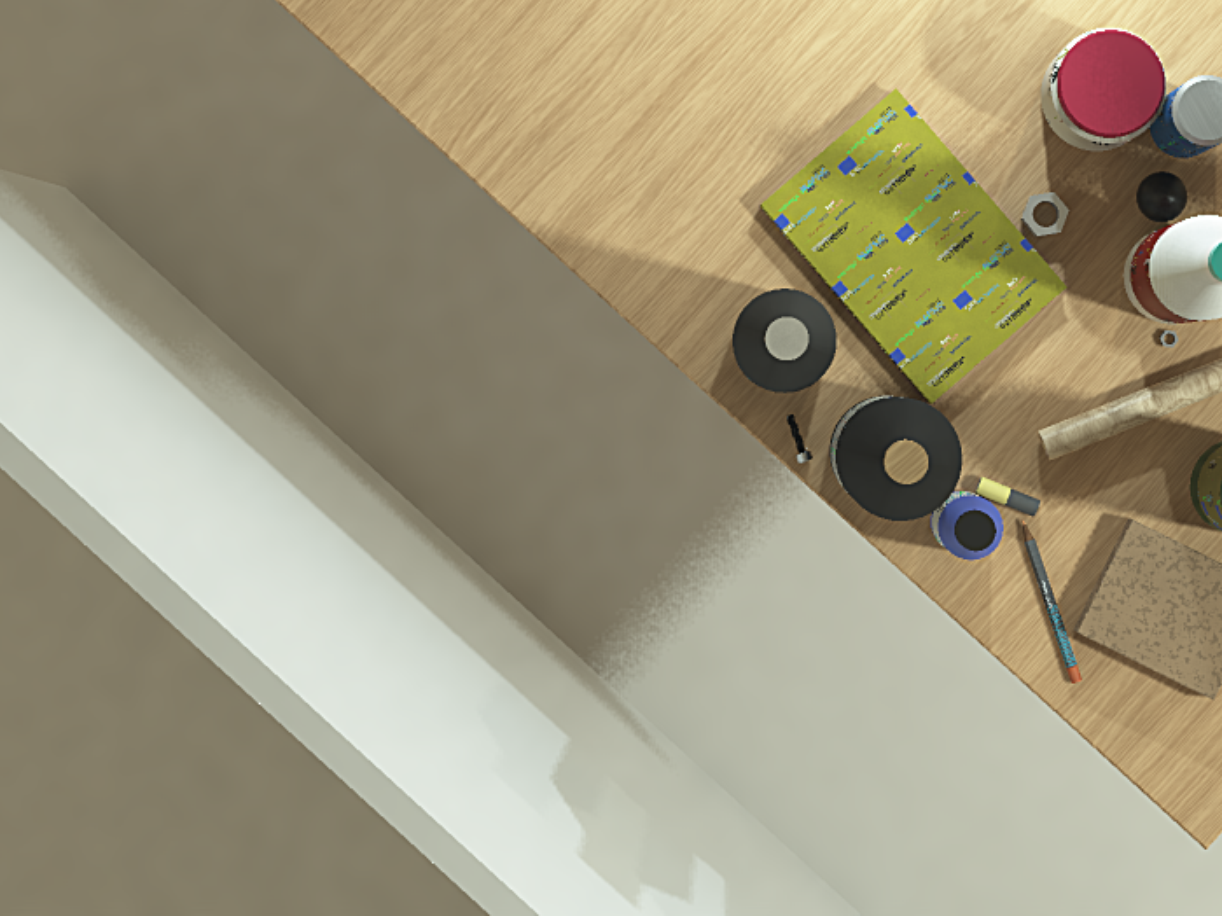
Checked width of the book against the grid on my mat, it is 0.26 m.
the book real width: 0.26 m
